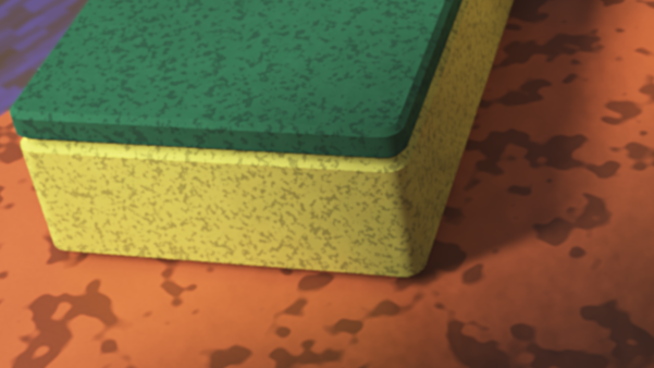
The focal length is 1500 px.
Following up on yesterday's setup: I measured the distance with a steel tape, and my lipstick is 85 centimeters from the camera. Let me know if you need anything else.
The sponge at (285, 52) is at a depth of 25.5 centimeters.
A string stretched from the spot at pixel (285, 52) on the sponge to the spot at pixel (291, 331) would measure 4.7 centimeters.
